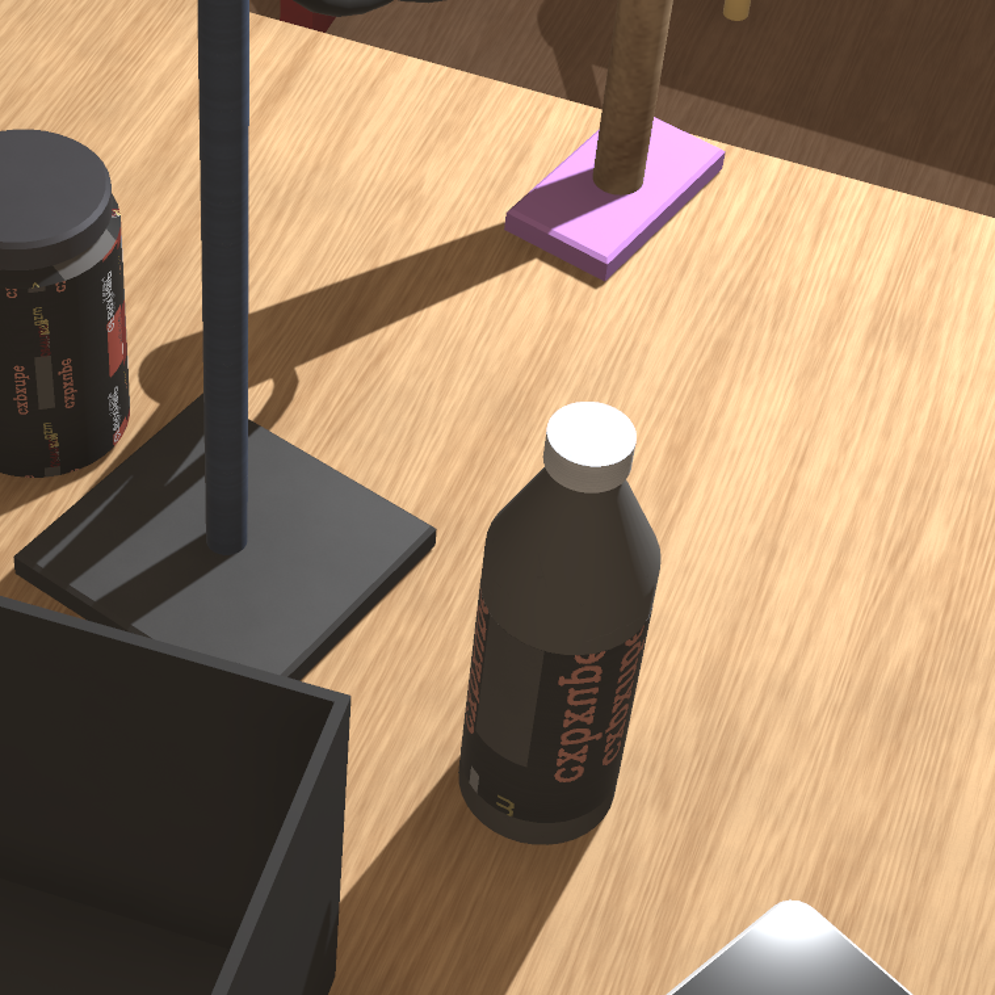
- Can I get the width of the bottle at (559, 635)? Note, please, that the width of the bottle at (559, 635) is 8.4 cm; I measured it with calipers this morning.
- 8.4 cm
